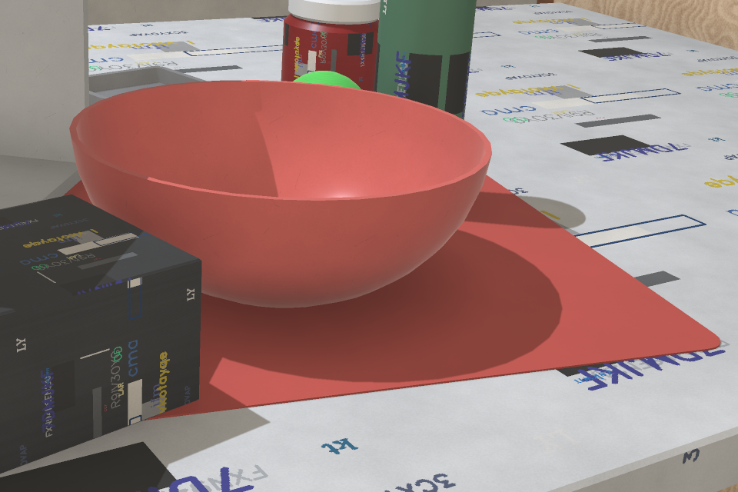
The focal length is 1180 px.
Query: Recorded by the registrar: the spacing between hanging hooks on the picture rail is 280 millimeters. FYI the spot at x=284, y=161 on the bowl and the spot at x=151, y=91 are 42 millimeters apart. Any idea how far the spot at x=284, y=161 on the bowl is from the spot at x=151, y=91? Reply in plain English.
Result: I'll go with the given 42 millimeters.
